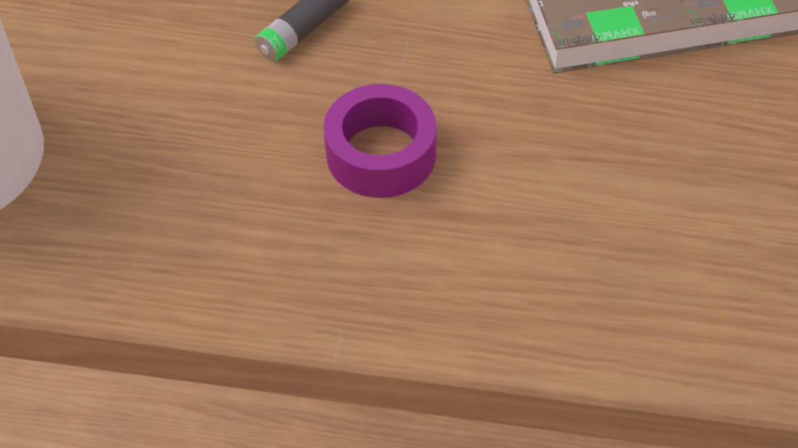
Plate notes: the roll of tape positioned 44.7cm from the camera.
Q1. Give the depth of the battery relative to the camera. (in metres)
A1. 0.466

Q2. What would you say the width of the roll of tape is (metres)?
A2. 0.036

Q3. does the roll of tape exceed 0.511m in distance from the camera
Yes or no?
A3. No.

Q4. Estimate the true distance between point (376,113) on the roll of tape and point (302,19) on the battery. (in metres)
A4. 0.05

